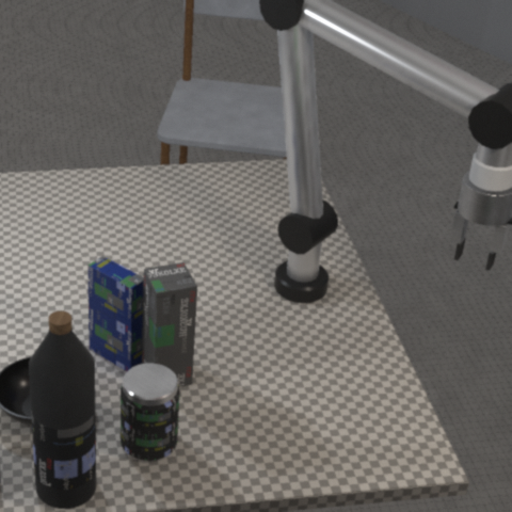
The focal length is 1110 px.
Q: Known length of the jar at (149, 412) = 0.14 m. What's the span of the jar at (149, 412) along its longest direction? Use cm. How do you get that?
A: Real span = 14.0 cm, as given
No estimate is needed, so the answer is 14.0 cm.
